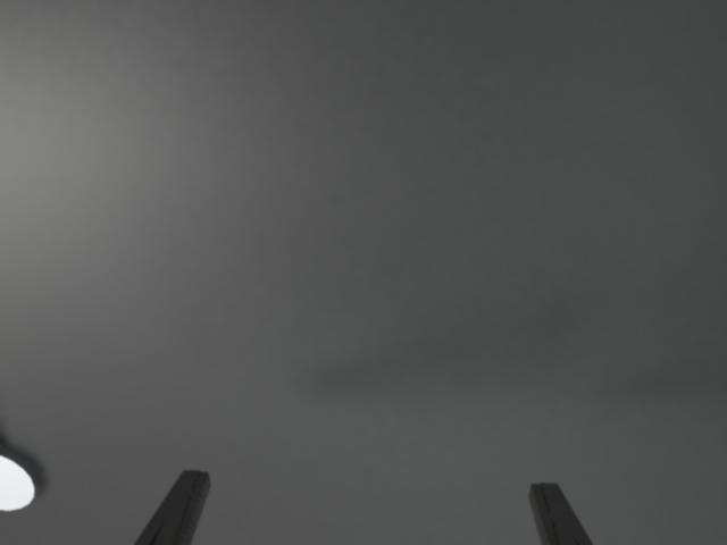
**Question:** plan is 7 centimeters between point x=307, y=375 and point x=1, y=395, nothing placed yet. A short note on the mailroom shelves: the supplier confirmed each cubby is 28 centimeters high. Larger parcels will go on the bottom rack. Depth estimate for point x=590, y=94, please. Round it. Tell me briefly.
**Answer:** Maybe 11 centimeters.

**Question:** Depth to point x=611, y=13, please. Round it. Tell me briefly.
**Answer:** I'd say 11 centimeters.

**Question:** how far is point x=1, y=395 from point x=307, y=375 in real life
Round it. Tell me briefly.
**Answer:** They're about 9 centimeters apart.

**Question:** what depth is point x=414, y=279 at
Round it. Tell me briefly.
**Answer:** It's about 14 centimeters away.

